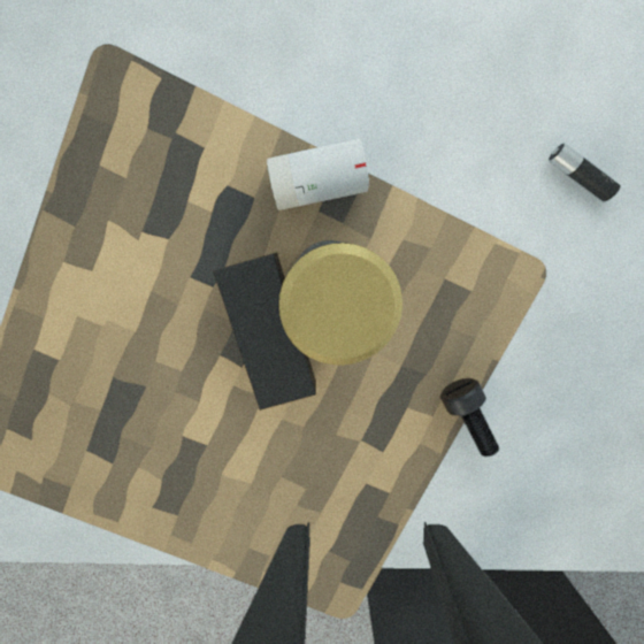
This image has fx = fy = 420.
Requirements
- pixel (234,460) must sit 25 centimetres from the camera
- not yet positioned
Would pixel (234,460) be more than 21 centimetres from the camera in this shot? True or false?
true

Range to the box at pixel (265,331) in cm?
28.4 centimetres

